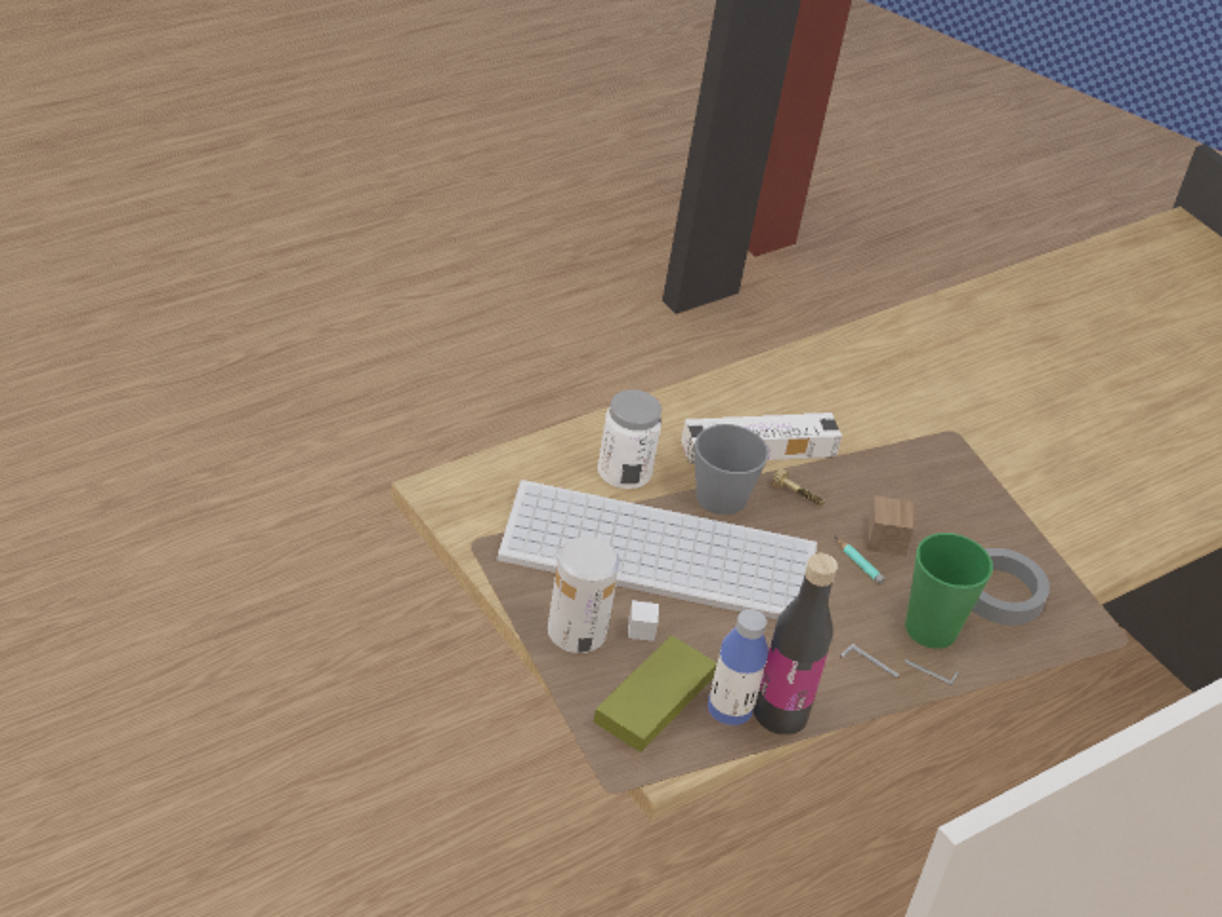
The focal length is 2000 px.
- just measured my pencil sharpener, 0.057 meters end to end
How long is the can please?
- 0.13 meters
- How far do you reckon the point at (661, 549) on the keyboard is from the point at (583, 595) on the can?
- 0.2 meters
